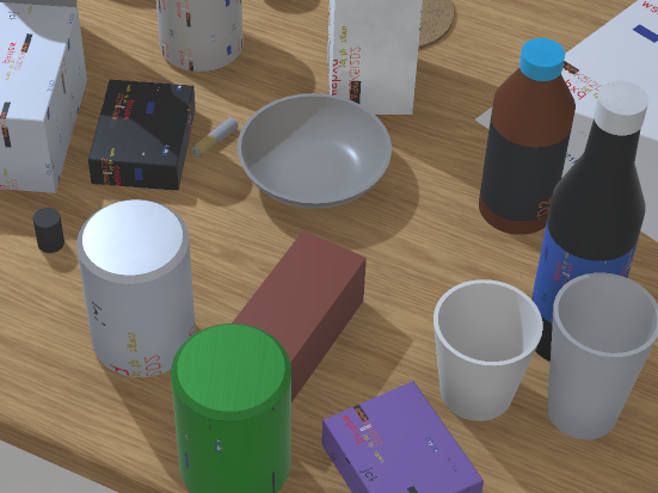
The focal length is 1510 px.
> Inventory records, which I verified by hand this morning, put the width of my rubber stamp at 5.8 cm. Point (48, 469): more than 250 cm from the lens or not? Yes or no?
No.
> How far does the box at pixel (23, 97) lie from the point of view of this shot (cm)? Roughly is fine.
The depth is 112 cm.
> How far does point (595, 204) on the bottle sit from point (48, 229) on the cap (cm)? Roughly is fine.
Close to 40 cm.
